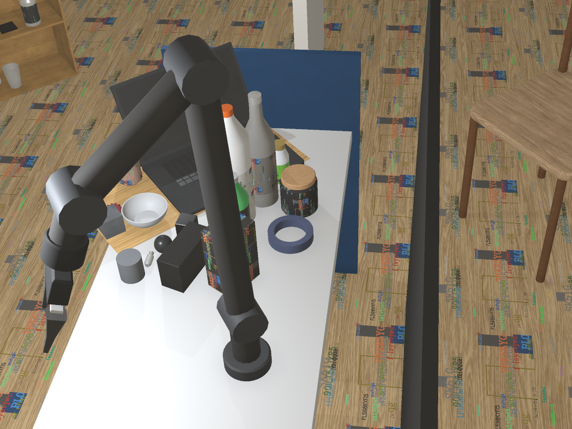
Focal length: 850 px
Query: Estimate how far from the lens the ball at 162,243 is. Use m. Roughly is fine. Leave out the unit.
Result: 1.9
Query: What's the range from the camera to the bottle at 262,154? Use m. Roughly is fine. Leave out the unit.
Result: 2
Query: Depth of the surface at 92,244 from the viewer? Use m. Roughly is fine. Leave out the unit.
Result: 3
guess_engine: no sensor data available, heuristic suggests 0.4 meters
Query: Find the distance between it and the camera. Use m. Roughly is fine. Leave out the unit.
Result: 3
